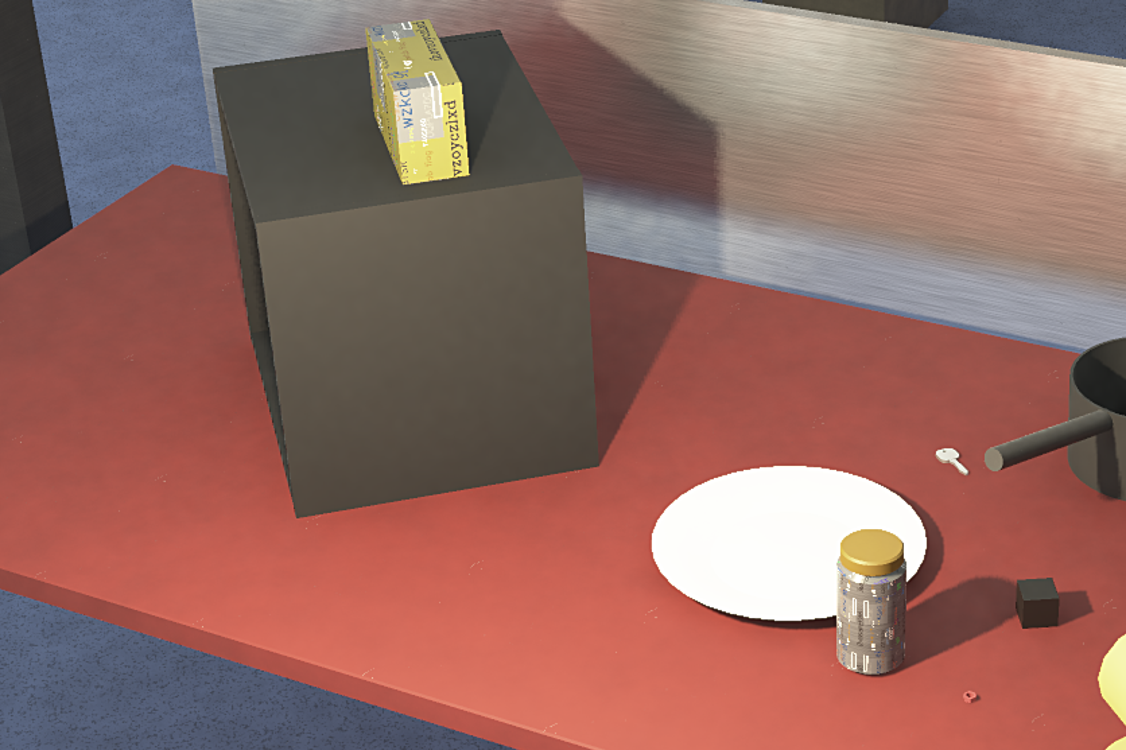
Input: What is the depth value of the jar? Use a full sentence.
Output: The jar has a depth from the camera of 2.09 m.
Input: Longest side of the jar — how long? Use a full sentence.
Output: The span of the jar along its longest direction is 0.13 m.
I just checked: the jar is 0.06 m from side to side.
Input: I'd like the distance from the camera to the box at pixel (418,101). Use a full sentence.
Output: The box at pixel (418,101) has a depth from the camera of 2.27 m.
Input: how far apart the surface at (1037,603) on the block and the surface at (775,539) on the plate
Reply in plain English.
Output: Straight-line distance, the surface at (1037,603) on the block to the surface at (775,539) on the plate: 0.28 m.
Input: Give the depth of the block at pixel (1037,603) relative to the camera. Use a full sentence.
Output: In camera coordinates, the block at pixel (1037,603) has a depth of 2.2 m.
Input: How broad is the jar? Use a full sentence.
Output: The physical width of the jar comes out to 0.06 m.
